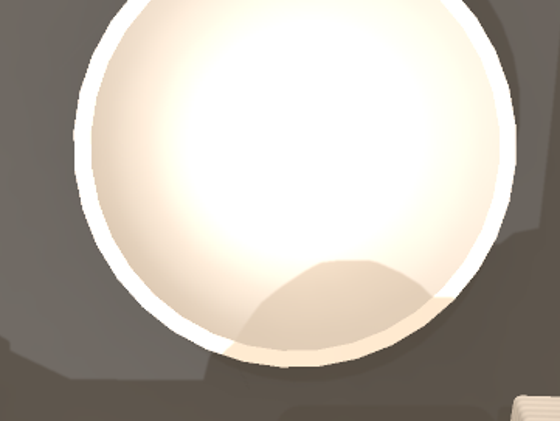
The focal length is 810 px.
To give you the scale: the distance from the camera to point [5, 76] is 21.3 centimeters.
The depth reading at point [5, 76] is 21.3 centimeters.
